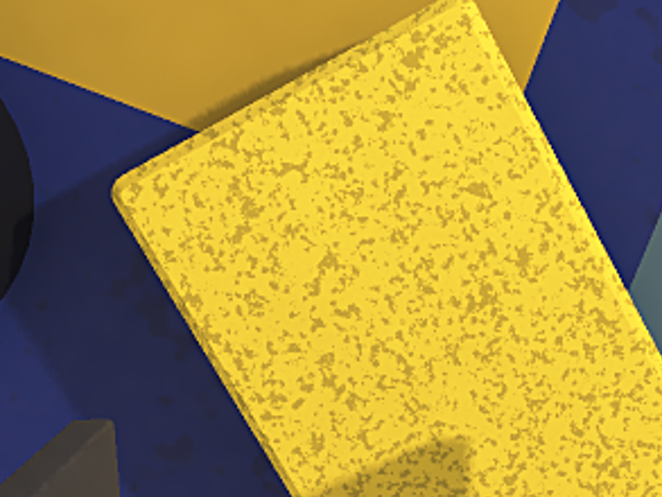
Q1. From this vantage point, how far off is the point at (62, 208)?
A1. 0.195 m

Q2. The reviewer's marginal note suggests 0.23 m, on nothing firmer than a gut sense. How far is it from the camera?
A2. 0.195 m

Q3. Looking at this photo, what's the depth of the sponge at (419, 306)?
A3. 0.16 m

